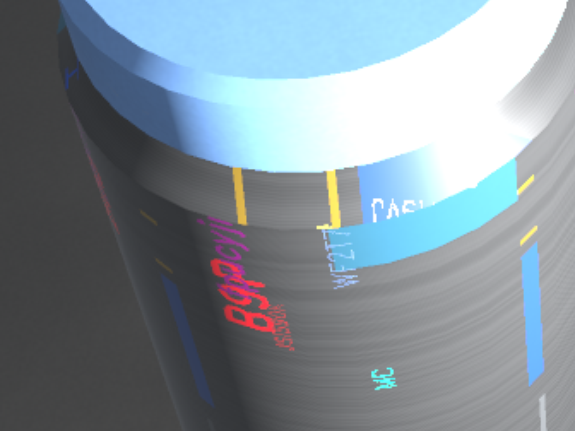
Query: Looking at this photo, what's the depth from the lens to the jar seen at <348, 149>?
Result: about 20.4 cm
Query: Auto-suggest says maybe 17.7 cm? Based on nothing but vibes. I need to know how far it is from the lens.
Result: about 20.4 cm
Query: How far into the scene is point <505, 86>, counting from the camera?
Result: about 20.9 cm
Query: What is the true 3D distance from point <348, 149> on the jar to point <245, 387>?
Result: about 5.1 cm
